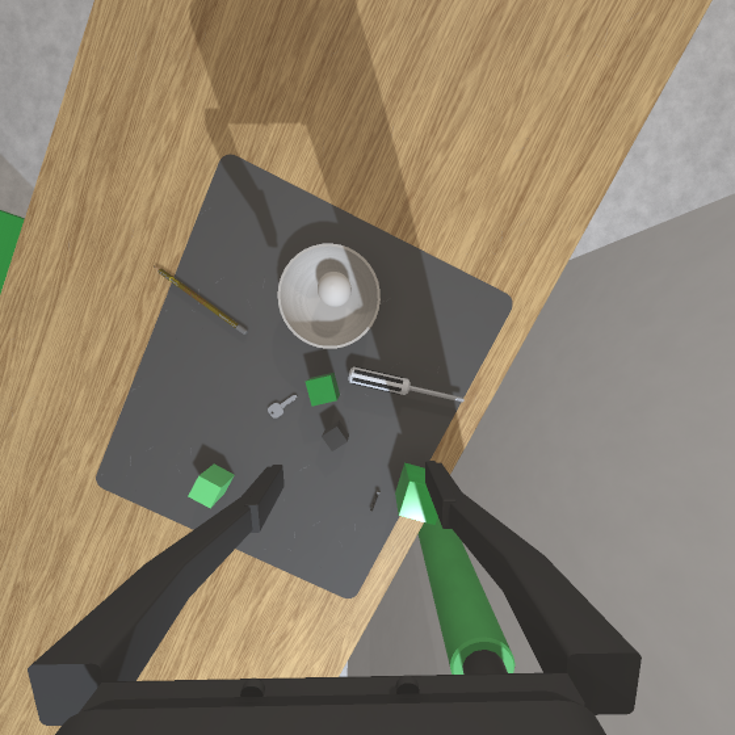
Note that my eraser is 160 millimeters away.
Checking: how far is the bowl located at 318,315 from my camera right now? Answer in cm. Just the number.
32.8

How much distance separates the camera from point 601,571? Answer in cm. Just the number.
40.5

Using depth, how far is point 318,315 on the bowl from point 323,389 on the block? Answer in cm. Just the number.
9.4

